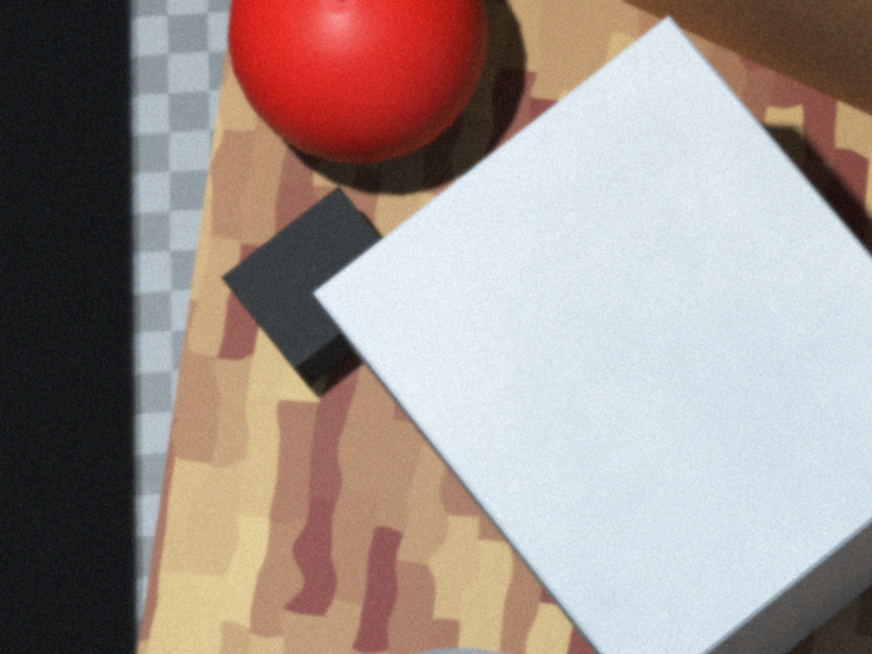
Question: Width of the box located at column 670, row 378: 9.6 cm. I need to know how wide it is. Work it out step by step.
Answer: True size ≈ 9.6 cm (from the question)
There's nothing to calculate: the width is 9.6 cm.
